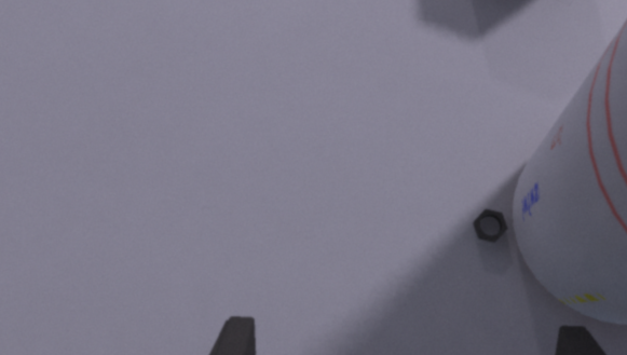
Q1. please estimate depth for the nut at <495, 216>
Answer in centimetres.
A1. Around 19.2 centimeters.

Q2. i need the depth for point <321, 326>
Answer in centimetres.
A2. Around 19.7 centimeters.

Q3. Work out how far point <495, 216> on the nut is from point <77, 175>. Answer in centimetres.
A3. Around 15.5 centimeters.

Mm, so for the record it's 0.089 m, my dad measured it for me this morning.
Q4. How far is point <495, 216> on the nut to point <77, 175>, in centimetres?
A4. 8.9 centimeters.

